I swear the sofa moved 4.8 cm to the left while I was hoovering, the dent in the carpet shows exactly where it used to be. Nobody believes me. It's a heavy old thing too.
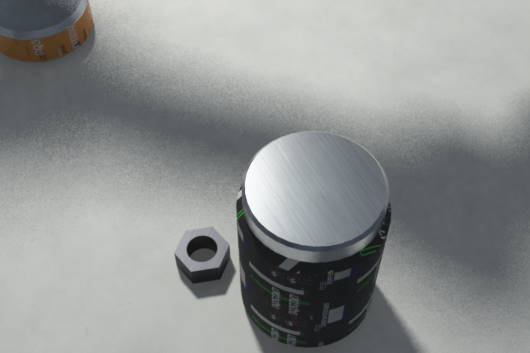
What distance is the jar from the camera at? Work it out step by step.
Actual size ≈ 8.3 cm
Opposite edges: (237, 221), (381, 256)
Apparent size = √((381 − 237)² + (256 − 221)²) = 148 px
Focal length ≈ 750 px
Distance = focal length × actual size ÷ apparent size = 750 × 8.3 ÷ 148 = 42.1 cm
